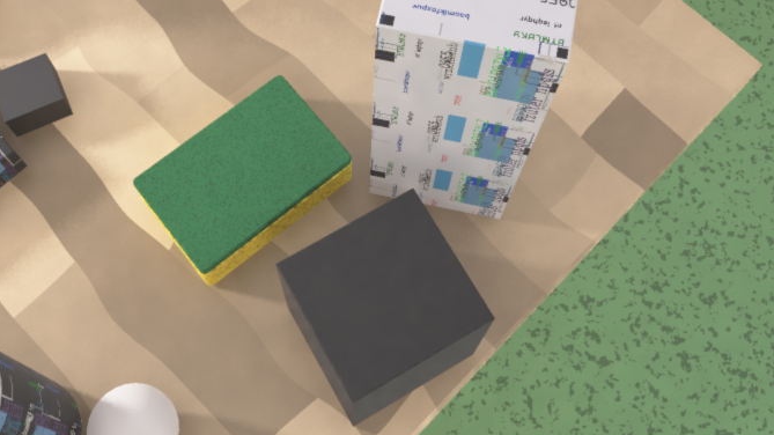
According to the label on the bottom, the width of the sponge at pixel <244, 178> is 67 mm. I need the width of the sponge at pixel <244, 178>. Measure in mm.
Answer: 67
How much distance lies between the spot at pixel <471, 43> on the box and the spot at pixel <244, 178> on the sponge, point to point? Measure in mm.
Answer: 192
